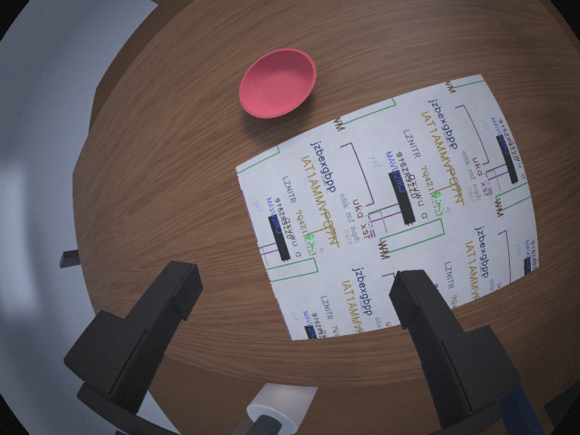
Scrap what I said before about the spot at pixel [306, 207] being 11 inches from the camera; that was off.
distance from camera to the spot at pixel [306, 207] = 8 inches.
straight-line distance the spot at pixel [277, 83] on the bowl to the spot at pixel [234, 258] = 8 inches.
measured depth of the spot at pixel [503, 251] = 5 inches.
